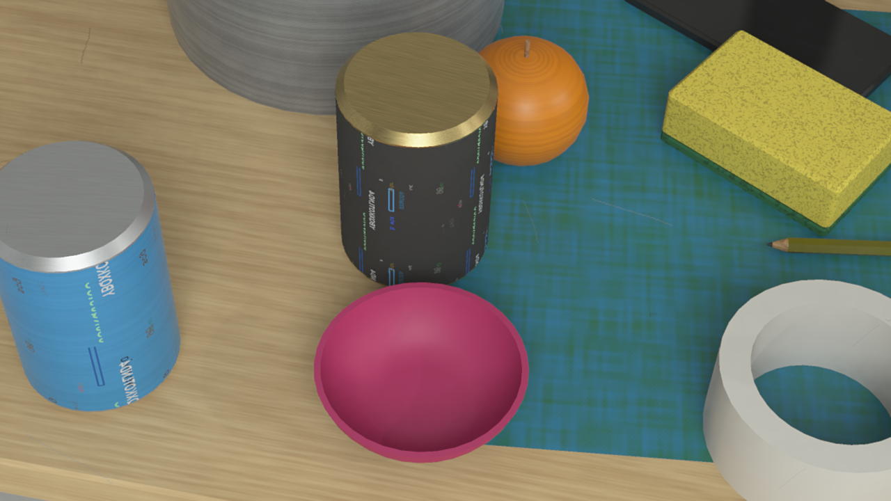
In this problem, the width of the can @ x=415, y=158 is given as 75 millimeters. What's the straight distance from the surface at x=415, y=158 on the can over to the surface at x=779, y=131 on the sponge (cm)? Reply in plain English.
Straight line: 22.2 cm.

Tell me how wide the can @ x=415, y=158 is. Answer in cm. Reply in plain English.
That's given as 7.5 cm.

